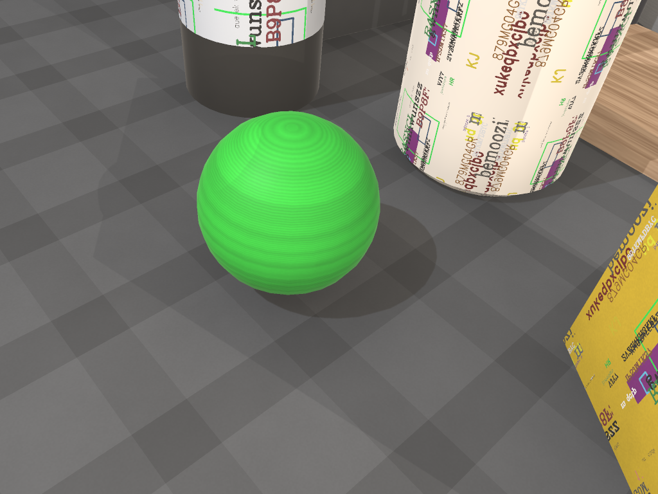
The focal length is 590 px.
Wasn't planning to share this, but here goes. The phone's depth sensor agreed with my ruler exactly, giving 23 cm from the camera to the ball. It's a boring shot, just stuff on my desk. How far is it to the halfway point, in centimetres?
11.5 cm
